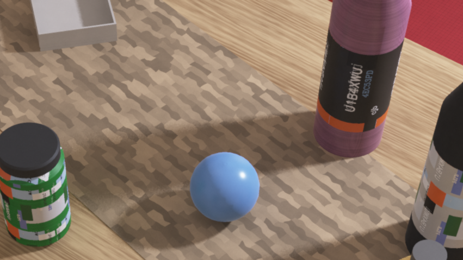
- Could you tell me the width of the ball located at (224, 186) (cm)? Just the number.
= 6.9
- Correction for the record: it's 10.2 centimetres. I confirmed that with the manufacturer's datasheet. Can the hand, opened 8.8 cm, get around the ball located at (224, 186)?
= no
